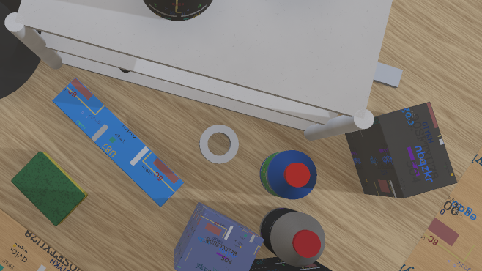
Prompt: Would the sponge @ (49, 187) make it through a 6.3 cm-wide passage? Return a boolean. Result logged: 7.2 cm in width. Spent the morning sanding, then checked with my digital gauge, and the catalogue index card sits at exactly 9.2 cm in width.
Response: false

